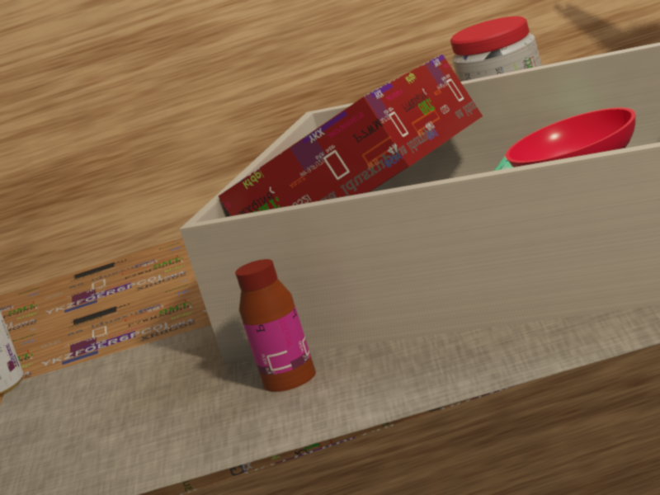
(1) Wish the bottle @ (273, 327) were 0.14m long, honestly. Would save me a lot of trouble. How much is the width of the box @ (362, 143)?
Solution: roughly 0.06m
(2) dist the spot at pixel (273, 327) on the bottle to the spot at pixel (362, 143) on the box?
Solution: roughly 0.17m
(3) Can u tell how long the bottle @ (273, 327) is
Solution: roughly 0.1m
